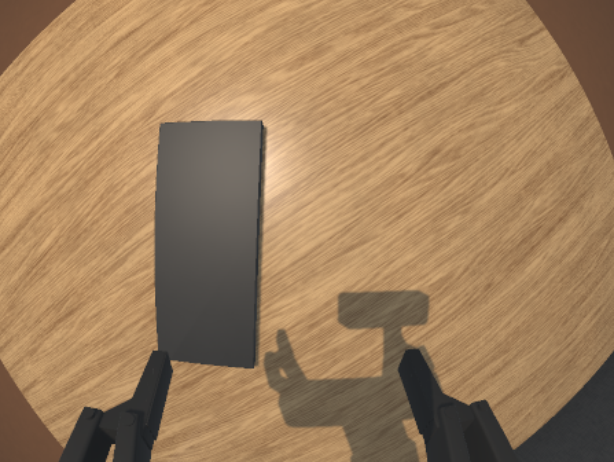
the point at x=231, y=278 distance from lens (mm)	305
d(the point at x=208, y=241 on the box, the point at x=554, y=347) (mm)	485
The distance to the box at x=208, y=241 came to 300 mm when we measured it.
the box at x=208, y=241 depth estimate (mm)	300
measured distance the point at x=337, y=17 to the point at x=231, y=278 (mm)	311
